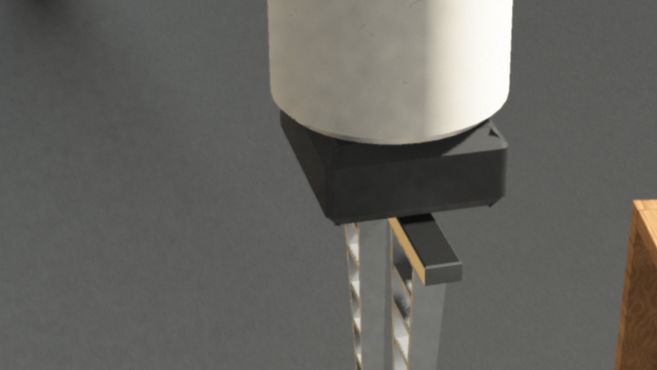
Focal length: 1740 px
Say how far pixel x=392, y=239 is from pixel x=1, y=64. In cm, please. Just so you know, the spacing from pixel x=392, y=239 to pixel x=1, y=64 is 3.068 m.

306.8

